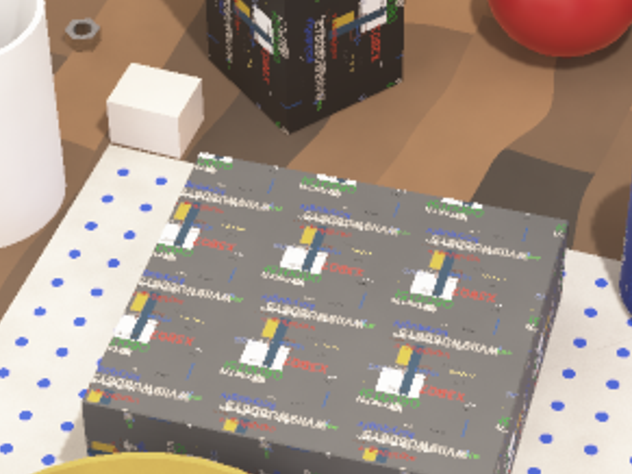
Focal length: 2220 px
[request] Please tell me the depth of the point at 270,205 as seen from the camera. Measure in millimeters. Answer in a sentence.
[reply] The distance from the camera to the point at 270,205 is 984 millimeters.
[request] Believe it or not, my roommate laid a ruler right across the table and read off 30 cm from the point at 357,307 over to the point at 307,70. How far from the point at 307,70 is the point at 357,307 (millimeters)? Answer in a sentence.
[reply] A straight line from the point at 357,307 to the point at 307,70 would be 300 millimeters long.
